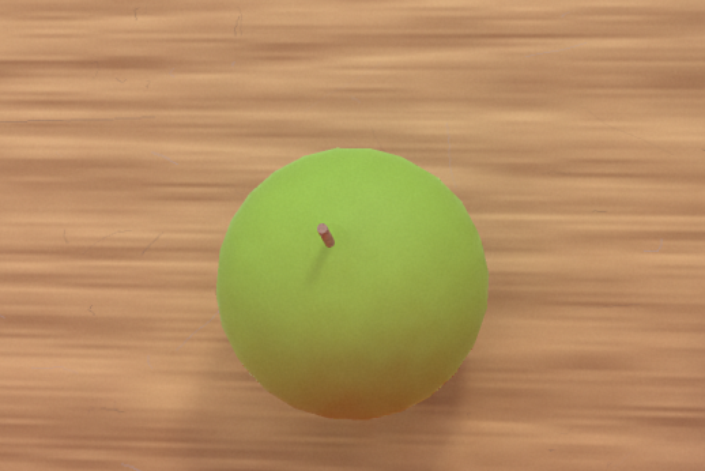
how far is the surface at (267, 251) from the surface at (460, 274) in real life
47 mm
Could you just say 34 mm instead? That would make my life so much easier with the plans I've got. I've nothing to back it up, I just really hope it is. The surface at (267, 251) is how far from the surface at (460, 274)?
47 mm
